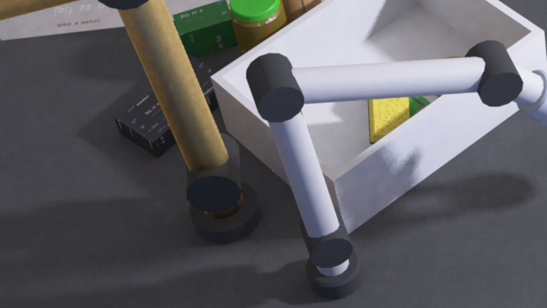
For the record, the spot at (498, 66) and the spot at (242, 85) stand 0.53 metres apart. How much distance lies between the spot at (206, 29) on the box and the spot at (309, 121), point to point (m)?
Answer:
about 0.24 metres
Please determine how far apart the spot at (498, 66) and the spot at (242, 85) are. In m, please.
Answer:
0.53 metres
